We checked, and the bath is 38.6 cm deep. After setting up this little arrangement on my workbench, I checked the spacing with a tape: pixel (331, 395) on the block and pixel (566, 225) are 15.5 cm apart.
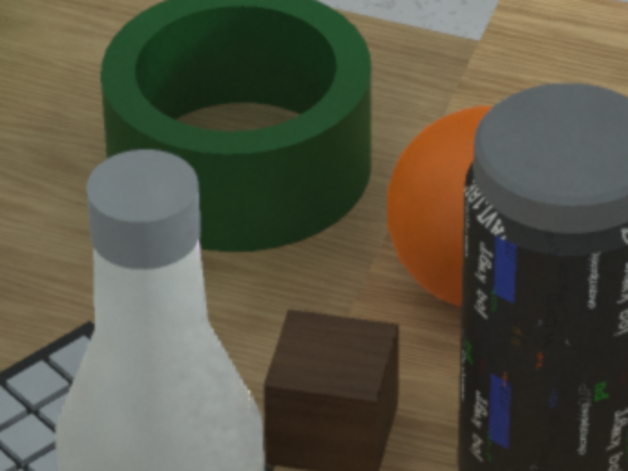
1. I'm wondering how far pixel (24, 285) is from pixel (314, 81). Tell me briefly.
17.3 cm
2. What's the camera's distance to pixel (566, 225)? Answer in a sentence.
That's 114.4 cm.
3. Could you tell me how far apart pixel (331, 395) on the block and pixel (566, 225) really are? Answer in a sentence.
I'll go with the given 15.5 cm.
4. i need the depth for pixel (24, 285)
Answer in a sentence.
It's 137.7 cm away.
